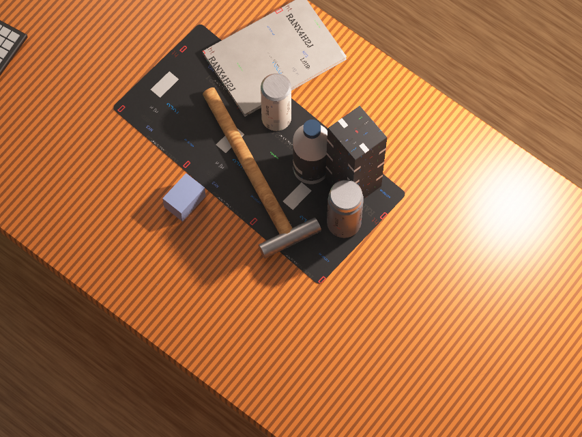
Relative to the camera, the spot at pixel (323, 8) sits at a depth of 4.14 metres.
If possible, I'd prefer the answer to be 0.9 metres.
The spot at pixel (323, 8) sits 4.14 metres from the camera.
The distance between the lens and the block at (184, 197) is 3.24 metres.
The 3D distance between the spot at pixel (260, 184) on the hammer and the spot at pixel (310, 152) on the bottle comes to 0.13 metres.
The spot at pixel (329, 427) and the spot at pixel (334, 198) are 0.39 metres apart.
